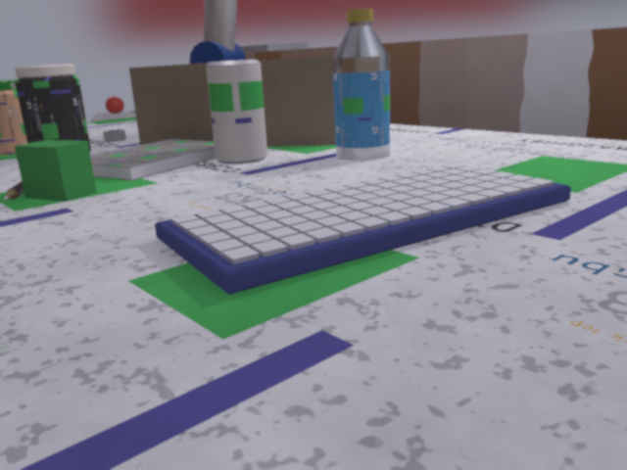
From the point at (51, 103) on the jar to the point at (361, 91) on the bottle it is 42.7 cm.
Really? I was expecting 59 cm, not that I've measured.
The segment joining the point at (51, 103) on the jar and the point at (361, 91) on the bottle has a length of 42.7 cm.
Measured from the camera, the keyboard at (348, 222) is 37.2 cm away.
